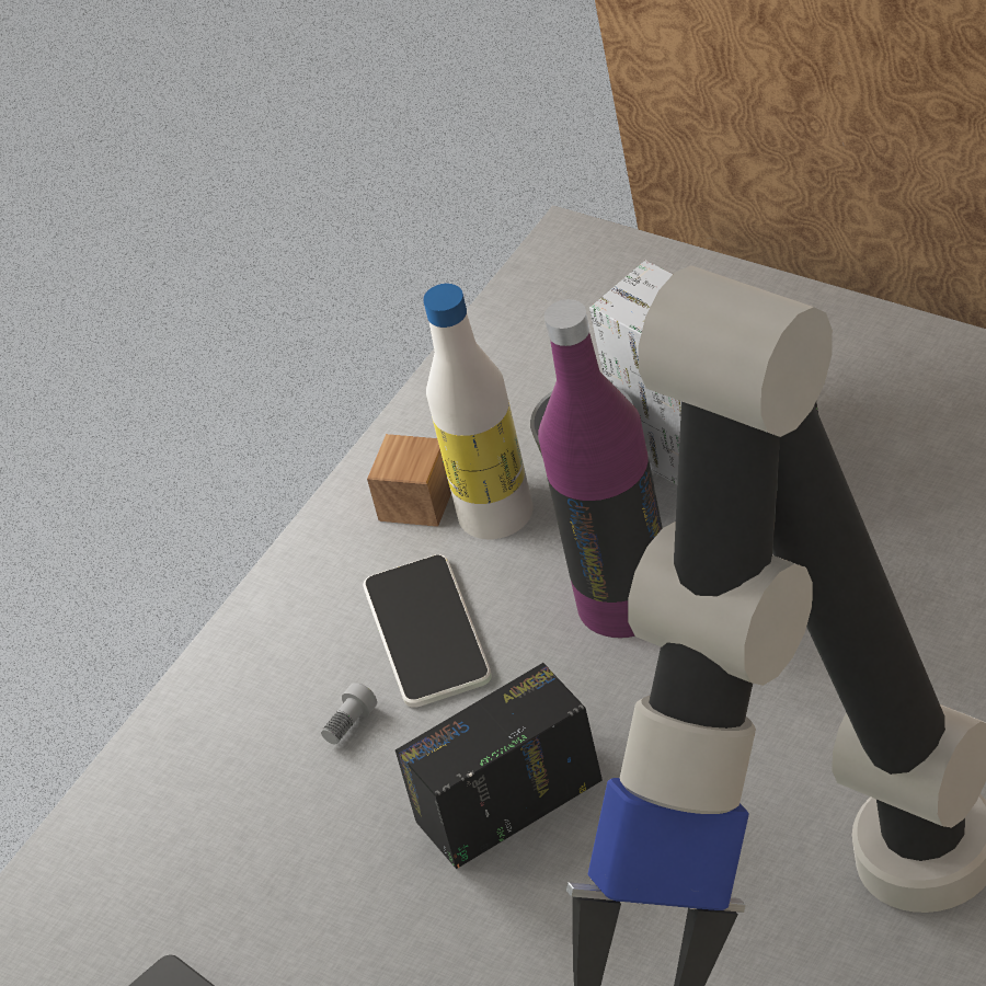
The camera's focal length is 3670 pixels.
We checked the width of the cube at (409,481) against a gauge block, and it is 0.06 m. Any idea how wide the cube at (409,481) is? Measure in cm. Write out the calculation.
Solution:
Physical span = 6.0 cm (from the question)
No estimate is needed, so the answer is 6.0 cm.
